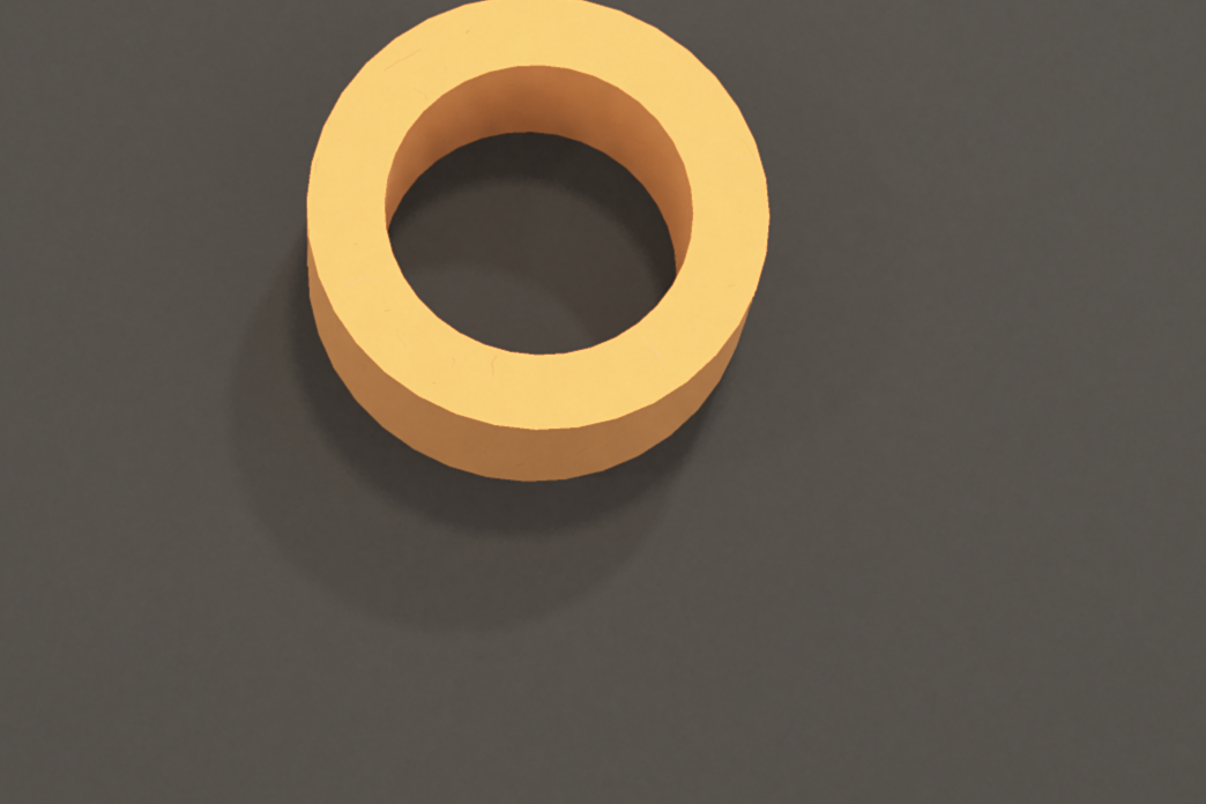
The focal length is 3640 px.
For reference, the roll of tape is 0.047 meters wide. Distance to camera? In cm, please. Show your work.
Real size ≈ 4.7 cm (given)
Endpoints: (311, 174), (751, 300)
Apparent size = √((751 - 311)² + (300 - 174)²) = 458 px
Depth = focal length × real size / apparent size = 3640 × 4.7 / 458 = 37.4 cm
